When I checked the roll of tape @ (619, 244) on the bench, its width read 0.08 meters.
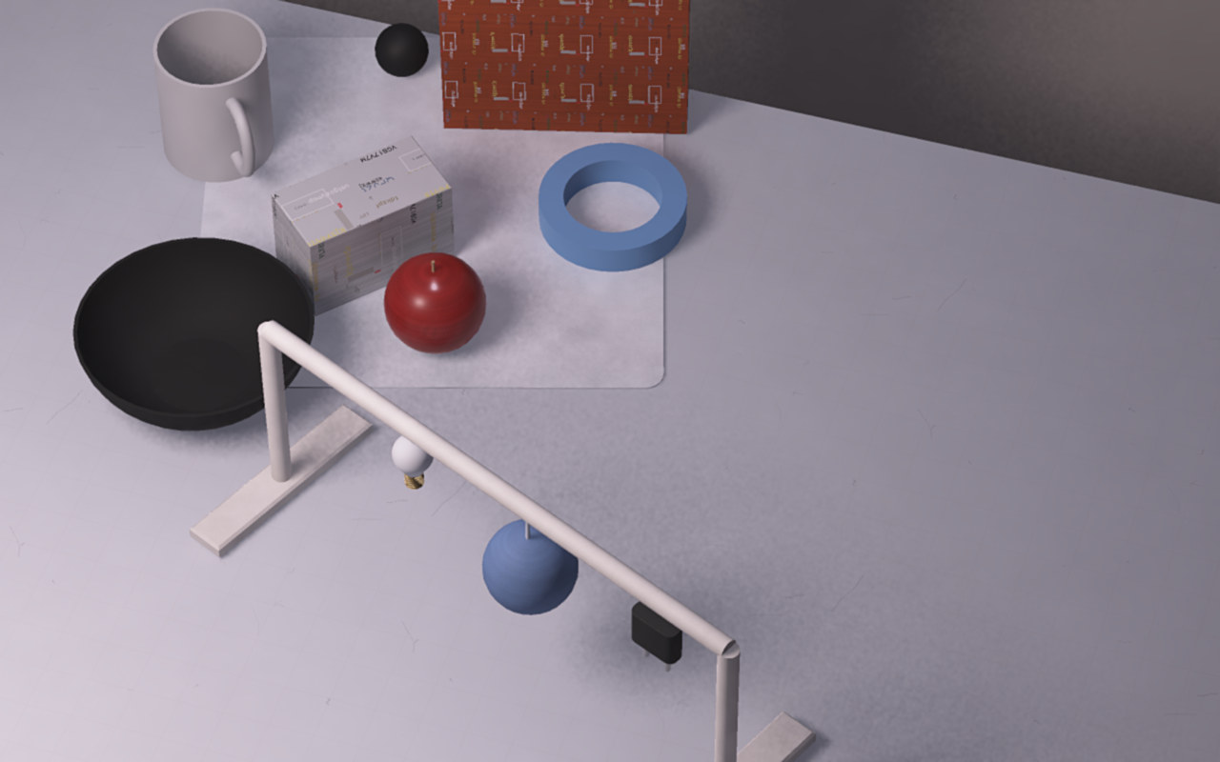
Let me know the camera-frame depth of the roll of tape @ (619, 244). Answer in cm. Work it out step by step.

Real size = 8.0 cm, as given
Opposite edges: (538, 207), (686, 207)
Size in pixels = 686 - 538 = 148 px
Focal length ≈ 4450 px
Depth = focal length · real size / size in pixels = 4450 · 8.0 / 148 = 240.5 cm
